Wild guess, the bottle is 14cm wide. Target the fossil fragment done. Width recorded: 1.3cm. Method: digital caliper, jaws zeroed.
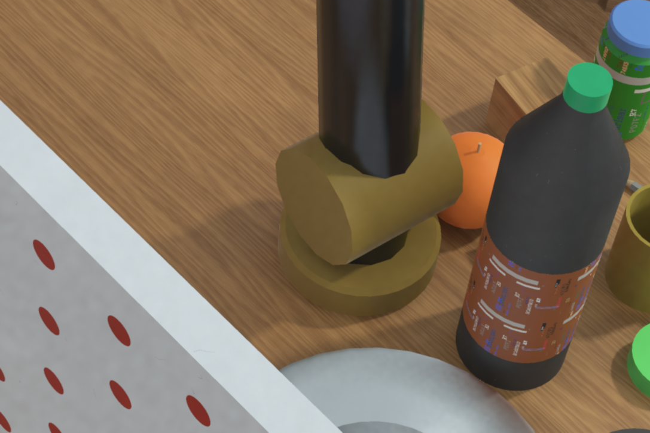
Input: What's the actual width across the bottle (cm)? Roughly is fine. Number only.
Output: 9
